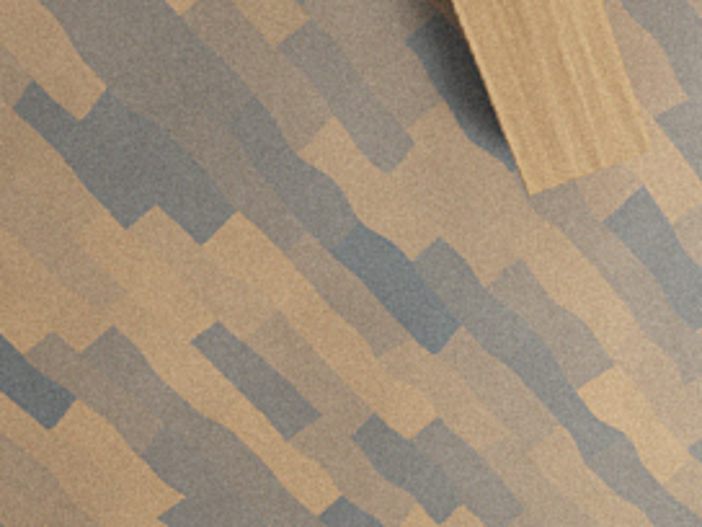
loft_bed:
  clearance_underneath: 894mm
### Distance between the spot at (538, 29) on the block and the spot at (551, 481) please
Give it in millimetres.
169mm

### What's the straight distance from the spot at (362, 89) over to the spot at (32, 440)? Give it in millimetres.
171mm

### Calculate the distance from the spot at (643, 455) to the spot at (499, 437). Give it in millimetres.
52mm

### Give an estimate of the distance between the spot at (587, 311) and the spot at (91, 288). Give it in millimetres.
162mm

